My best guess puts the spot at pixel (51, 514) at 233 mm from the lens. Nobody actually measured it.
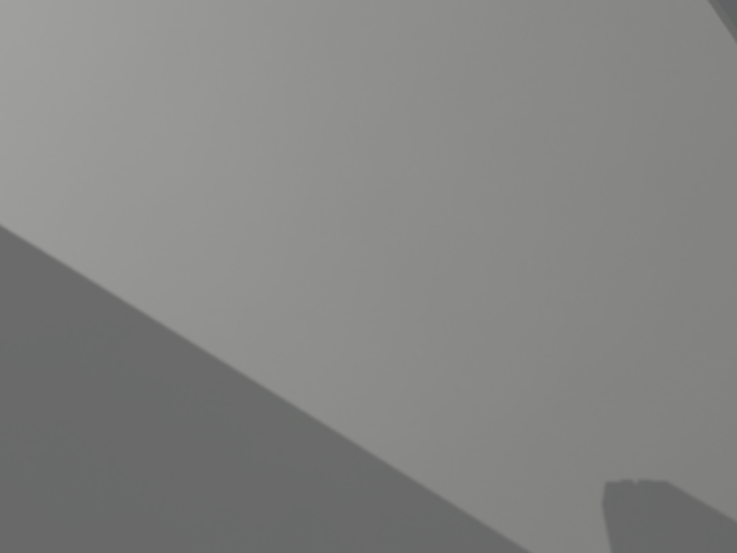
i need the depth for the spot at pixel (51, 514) 211 mm
